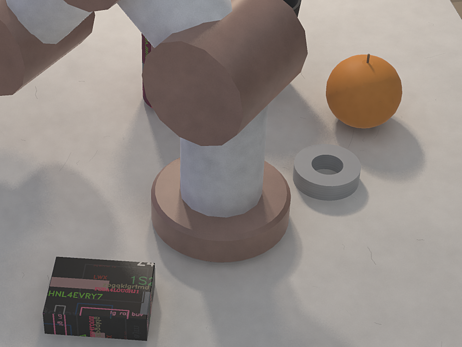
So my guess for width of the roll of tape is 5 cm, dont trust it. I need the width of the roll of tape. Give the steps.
Depth ≈ 113.6 cm
Opposite edges: (293, 168), (359, 176)
Span in pixels = √((359 − 293)² + (176 − 168)²) = 66 px
Focal length ≈ 1140 px
Real span = depth × span in pixels / focal length = 113.6 × 66 / 1140 = 6.6 cm
